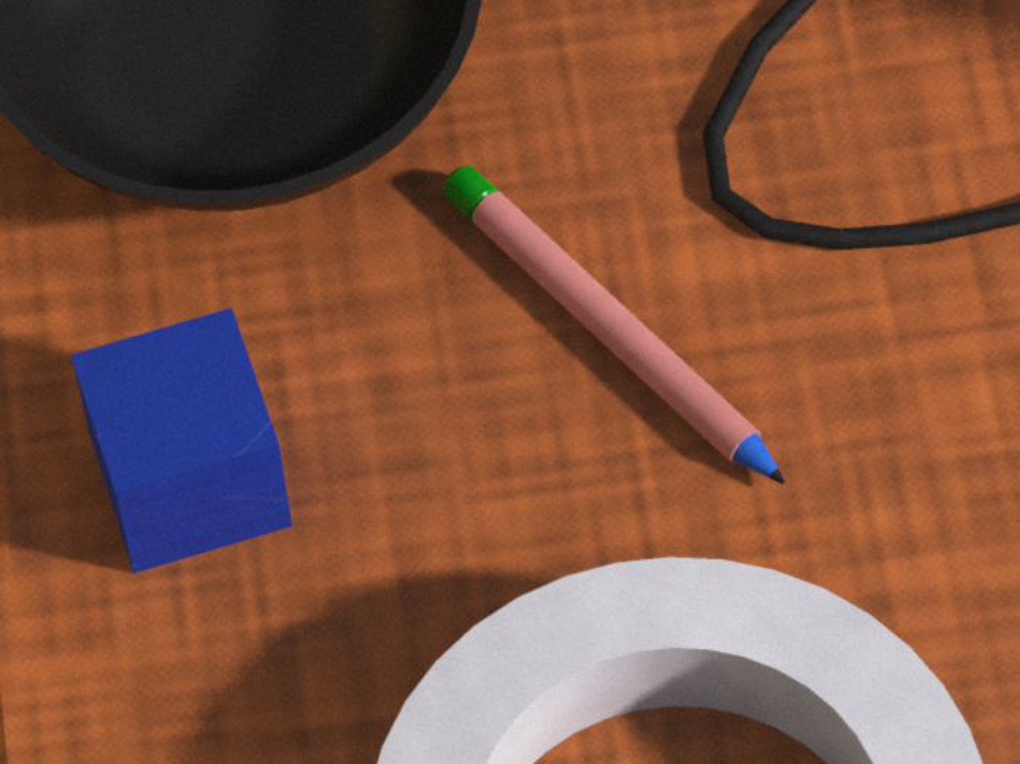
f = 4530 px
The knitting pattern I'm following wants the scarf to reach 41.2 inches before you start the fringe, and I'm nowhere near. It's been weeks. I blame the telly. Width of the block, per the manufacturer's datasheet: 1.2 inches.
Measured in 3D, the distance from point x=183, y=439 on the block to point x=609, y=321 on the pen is 3.4 inches.
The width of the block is 1.2 inches.
